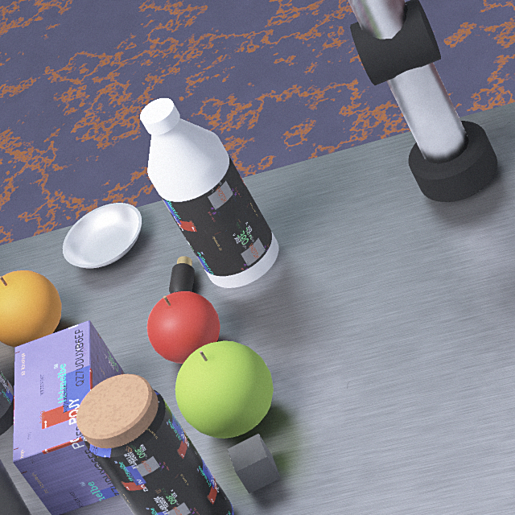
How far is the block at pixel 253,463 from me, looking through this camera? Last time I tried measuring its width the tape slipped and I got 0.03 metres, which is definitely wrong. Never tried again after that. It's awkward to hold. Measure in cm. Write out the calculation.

True span: about 3.1 cm
Opposite edges: (235, 472), (271, 454)
Span in pixels = sqrt((271 - 235)^2 + (472 - 454)^2) = 40 px
Focal length: about 2250 px
Depth = focal length * true span / span in pixels = 2250 * 3.1 / 40 = 174.4 cm
